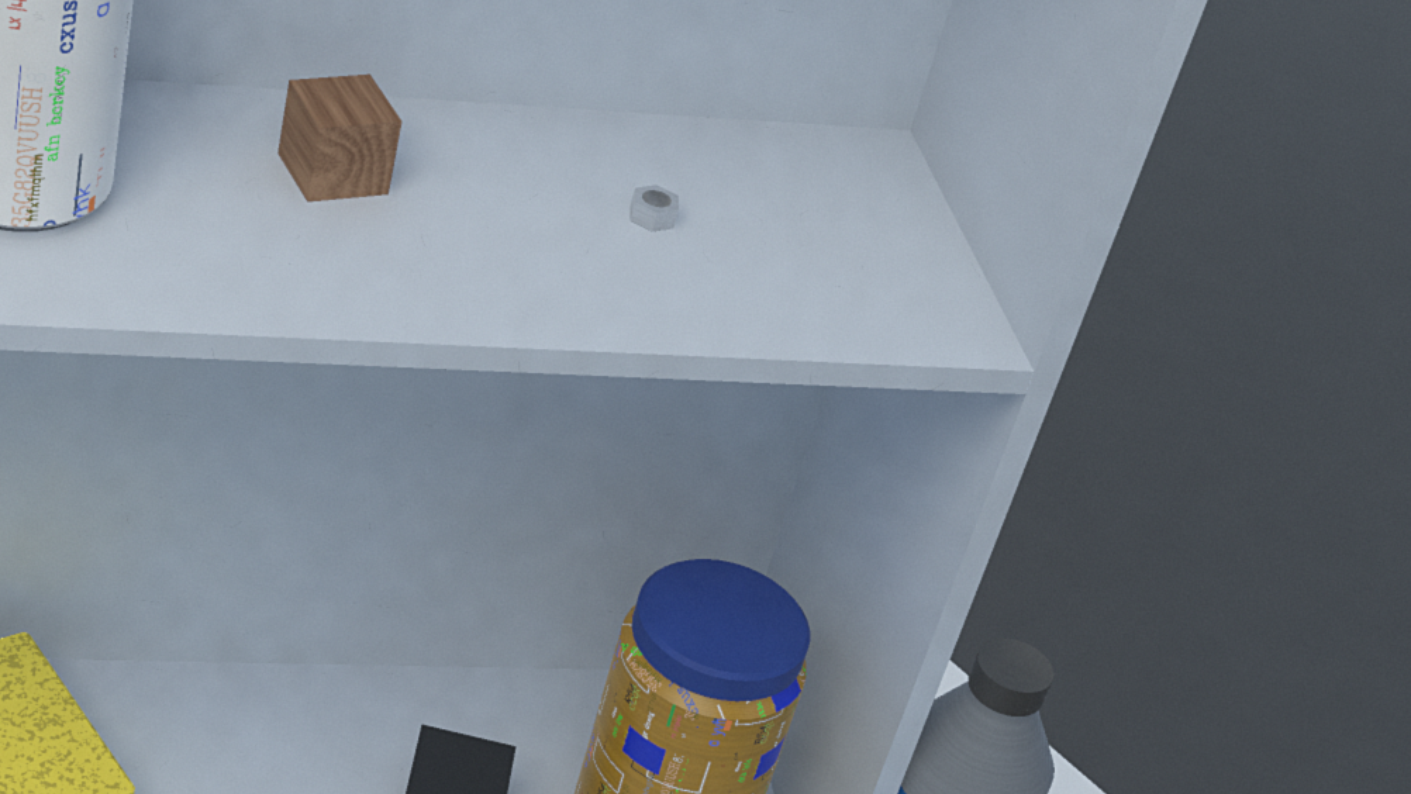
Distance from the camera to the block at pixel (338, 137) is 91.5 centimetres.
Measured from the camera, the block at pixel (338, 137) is 91.5 centimetres away.
